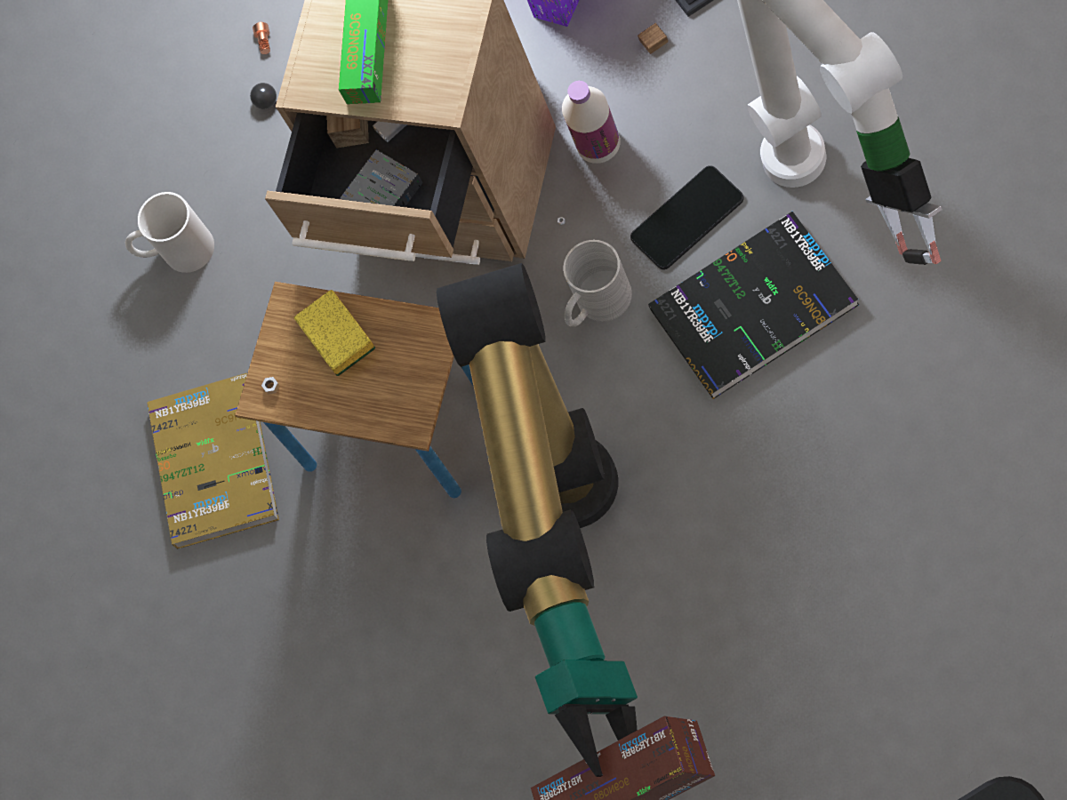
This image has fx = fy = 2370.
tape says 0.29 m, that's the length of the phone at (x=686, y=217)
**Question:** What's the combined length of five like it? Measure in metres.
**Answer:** 1.45

